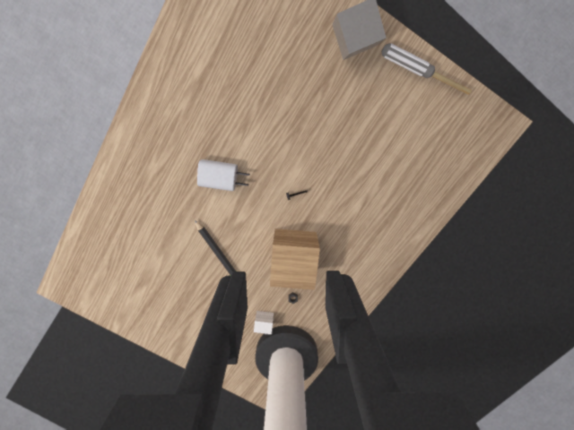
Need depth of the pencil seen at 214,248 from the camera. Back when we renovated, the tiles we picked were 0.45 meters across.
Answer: 0.407 meters
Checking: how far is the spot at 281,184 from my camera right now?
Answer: 0.391 meters
